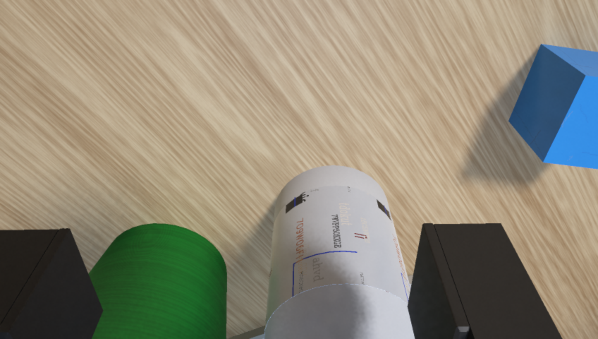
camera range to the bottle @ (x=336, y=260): 5.7 inches
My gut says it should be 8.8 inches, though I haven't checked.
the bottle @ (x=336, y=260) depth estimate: 5.7 inches
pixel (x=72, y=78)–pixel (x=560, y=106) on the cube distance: 6.7 inches
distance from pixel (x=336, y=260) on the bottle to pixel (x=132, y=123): 3.9 inches
